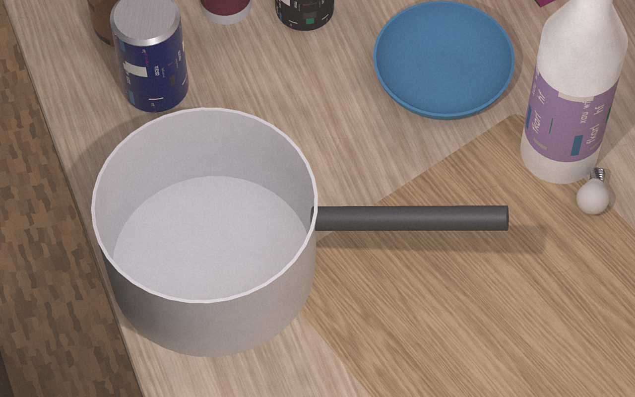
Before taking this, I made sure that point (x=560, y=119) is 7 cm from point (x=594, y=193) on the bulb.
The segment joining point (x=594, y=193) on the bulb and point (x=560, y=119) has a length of 7 cm.
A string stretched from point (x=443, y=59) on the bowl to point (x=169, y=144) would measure 23 cm.
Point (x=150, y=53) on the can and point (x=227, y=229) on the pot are 14 cm apart.
